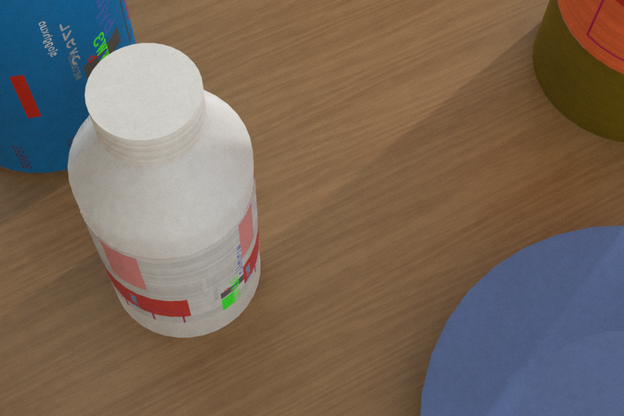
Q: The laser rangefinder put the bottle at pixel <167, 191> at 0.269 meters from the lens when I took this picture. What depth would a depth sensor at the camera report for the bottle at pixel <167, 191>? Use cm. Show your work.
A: Distance ~ 26.9 cm, as given
Answer: 26.9 cm
